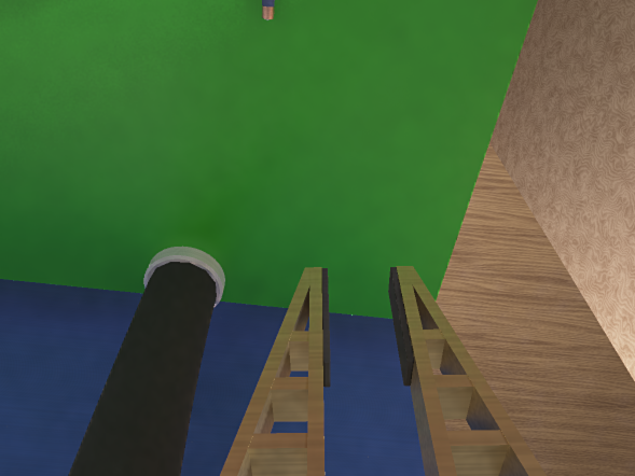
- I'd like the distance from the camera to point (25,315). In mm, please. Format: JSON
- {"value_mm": 669}
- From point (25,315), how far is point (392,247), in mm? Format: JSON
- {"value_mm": 468}
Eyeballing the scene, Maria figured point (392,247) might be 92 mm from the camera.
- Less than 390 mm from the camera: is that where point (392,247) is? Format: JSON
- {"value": false}
